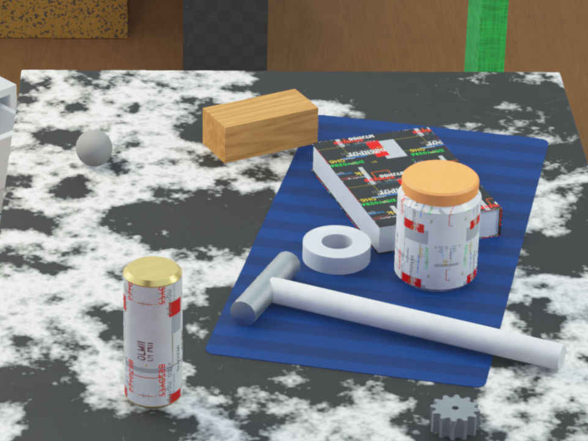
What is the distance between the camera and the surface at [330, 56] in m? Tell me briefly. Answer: Maybe 4.8 metres.
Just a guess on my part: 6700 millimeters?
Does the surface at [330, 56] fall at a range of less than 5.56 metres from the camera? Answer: Yes.
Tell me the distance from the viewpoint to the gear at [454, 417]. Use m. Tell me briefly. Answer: Roughly 2.21 metres.
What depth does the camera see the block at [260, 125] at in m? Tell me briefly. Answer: About 2.69 metres from the camera.
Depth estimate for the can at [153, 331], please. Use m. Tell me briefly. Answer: 2.21 metres or so.
